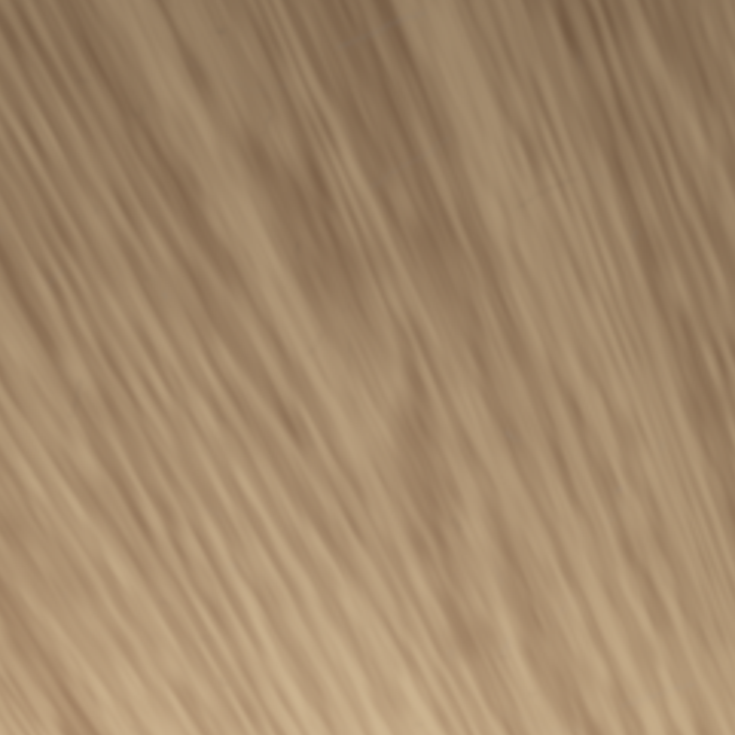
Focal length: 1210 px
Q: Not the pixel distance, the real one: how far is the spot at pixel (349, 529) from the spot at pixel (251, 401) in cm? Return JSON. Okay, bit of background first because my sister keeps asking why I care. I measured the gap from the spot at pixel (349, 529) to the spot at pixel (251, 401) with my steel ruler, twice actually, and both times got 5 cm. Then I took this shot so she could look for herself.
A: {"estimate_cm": 5}
